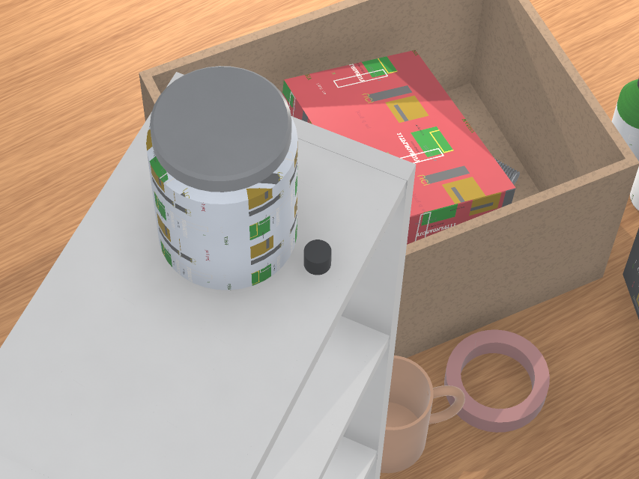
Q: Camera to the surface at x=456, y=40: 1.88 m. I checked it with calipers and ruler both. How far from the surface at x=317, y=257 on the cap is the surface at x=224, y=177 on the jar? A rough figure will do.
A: 0.13 m
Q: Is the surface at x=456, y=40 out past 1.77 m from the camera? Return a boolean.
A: true
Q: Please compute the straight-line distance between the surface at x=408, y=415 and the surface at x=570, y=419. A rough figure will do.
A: 0.17 m
